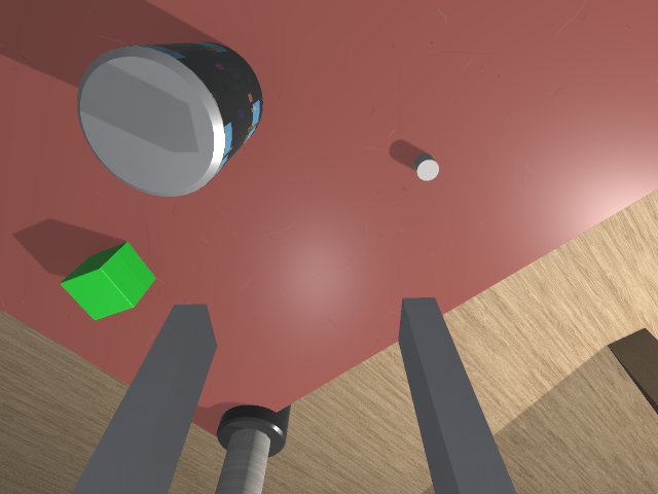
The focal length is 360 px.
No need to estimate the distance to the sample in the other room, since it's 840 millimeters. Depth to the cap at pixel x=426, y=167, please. 279 millimeters.
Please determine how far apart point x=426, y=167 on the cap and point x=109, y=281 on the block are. 281 millimeters.
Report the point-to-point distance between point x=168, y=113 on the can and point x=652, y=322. 1663 millimeters.
